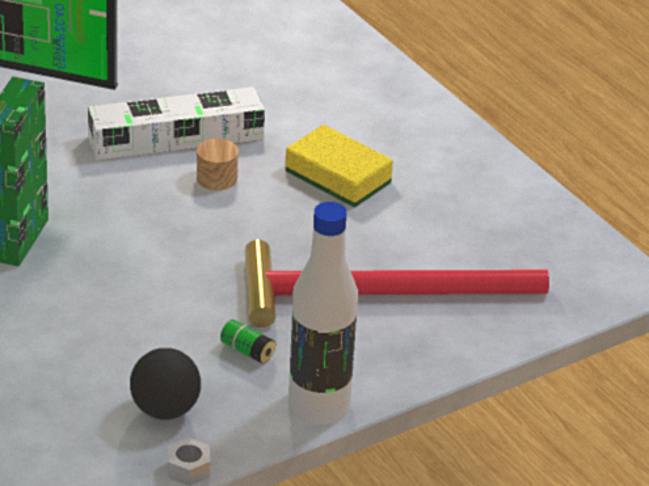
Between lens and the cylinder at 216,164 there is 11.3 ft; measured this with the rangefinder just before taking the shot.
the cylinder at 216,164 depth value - 11.3 ft
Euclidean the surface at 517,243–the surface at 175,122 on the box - 1.7 ft
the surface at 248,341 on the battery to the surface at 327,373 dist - 0.6 ft
